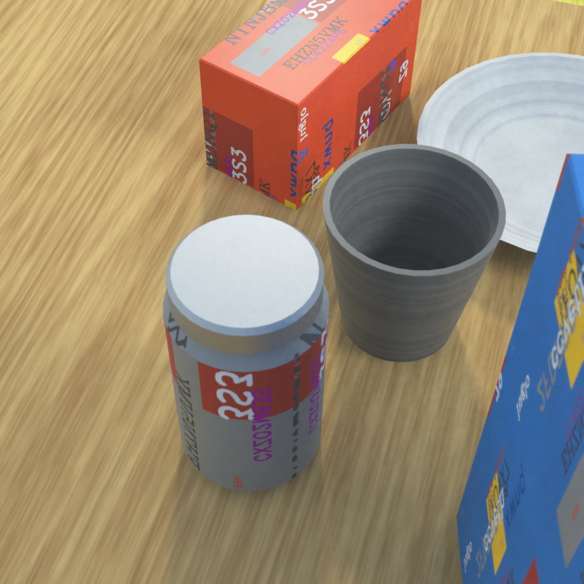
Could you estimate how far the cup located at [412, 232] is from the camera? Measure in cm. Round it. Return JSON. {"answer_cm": 48}
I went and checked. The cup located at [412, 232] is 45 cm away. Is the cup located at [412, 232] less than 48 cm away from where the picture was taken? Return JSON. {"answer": true}
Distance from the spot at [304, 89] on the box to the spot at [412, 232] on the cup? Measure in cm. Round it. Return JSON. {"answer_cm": 8}
